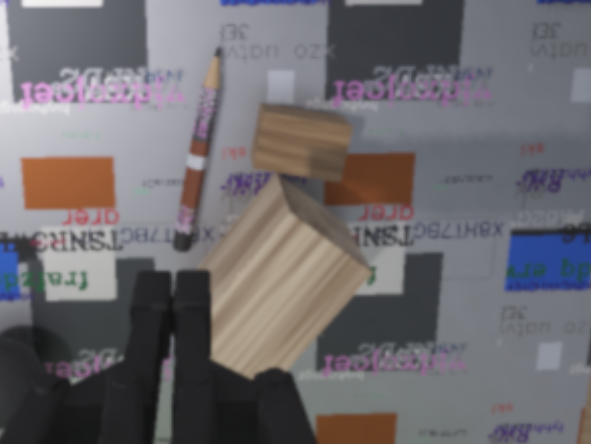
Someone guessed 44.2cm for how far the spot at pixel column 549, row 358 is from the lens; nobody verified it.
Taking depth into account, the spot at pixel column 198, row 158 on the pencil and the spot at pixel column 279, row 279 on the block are 7.1cm apart.
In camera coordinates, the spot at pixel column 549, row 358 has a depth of 38.6cm.
